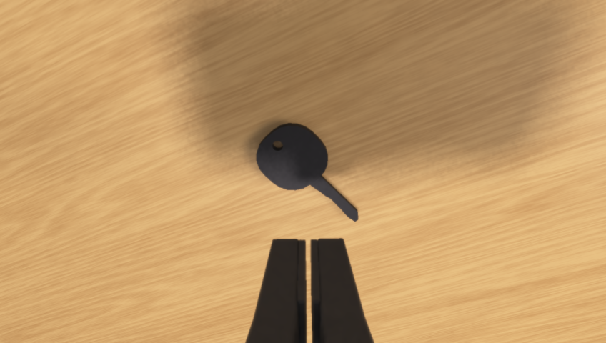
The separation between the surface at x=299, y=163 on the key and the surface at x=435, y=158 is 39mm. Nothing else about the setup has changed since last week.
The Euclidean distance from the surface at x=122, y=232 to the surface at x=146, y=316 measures 42mm.
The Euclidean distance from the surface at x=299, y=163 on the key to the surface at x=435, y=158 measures 39mm.
